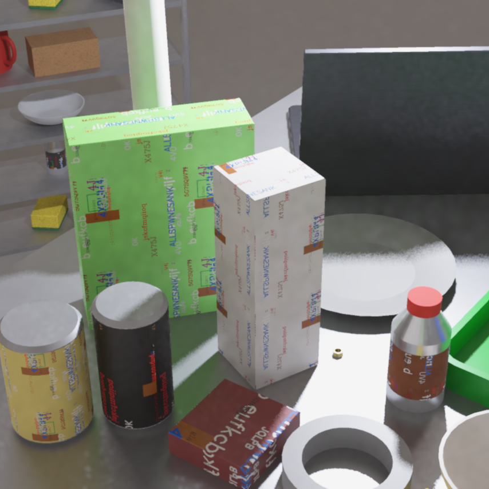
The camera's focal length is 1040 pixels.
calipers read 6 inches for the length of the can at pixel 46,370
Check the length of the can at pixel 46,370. 6 inches.
